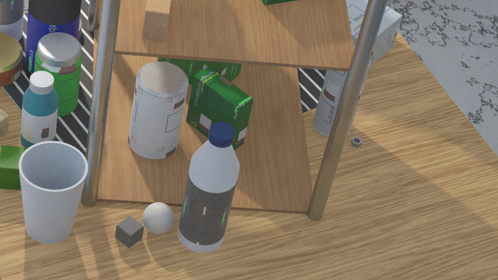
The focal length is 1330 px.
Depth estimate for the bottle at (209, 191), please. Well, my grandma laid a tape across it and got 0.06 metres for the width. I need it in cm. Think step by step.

True size = 6.0 cm, as given
Edges: (187, 182), (234, 191)
Size in pixels = √((234 - 187)² + (191 - 182)²) = 48 px
Distance = focal length · true size / size in pixels = 1330 · 6.0 / 48 = 166.2 cm
